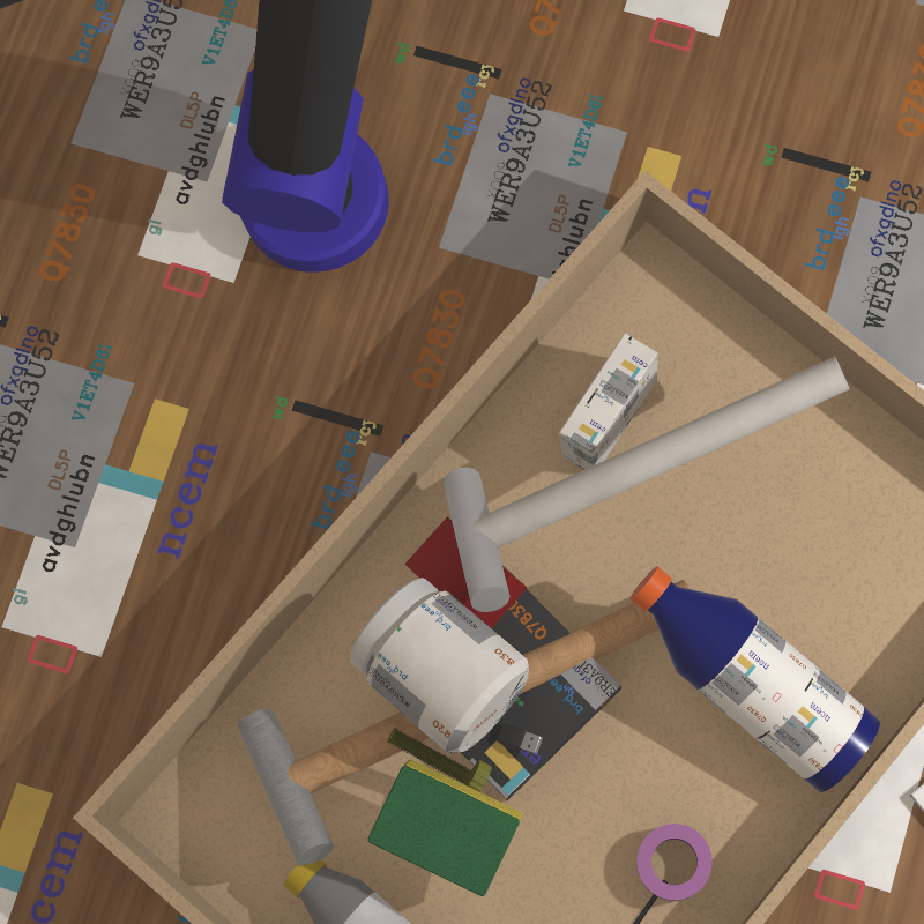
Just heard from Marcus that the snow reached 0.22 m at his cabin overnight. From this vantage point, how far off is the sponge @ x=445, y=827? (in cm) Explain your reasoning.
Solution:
Physical size: about 6.1 cm
Endpoints: (425, 869), (464, 786)
Size in the image = sqrt((464 - 425)^2 + (869 - 786)^2) = 92 px
Focal length: about 2120 px
Depth = focal length * physical size / size in the image = 2120 * 6.1 / 92 = 140.6 cm
